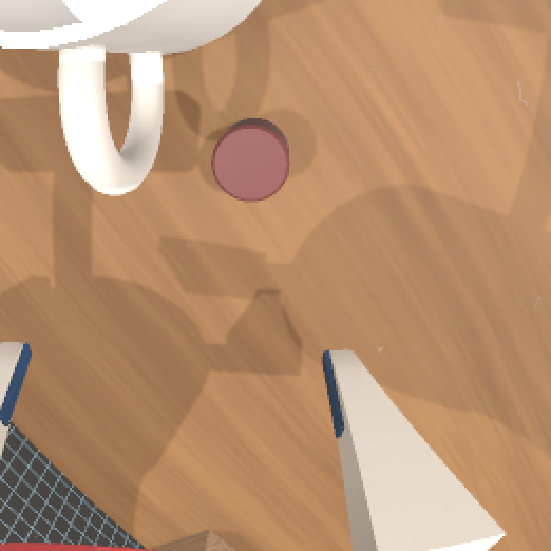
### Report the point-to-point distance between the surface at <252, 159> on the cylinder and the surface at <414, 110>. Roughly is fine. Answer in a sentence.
I'd say 6 cm.

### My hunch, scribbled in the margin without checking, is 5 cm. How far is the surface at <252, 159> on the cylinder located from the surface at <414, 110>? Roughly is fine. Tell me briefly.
Around 6 cm.

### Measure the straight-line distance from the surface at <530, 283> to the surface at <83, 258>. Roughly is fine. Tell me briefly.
Just about 18 cm.

